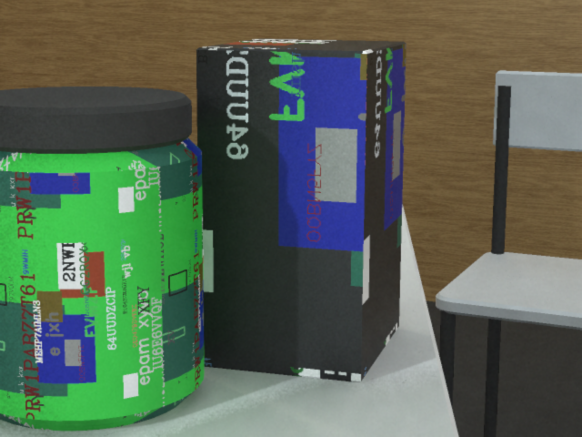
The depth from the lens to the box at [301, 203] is 0.423 meters.
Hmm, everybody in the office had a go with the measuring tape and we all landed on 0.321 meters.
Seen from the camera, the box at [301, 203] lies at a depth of 0.321 meters.
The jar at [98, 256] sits 0.279 meters from the camera.
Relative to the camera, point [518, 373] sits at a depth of 2.332 meters.
